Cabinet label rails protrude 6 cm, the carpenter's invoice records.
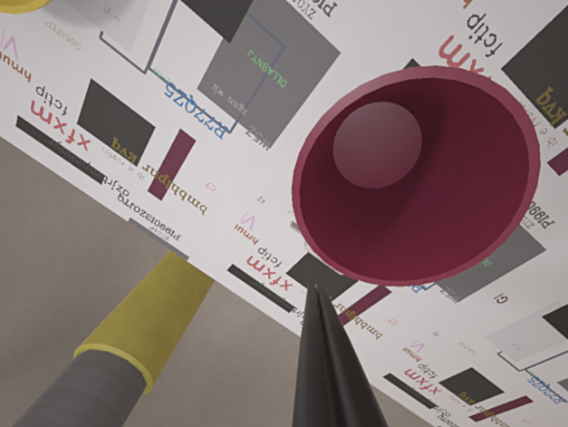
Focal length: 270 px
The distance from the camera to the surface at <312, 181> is 11.9 cm.
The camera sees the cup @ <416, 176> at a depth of 15.7 cm.
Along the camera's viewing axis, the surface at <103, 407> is 24.1 cm out.
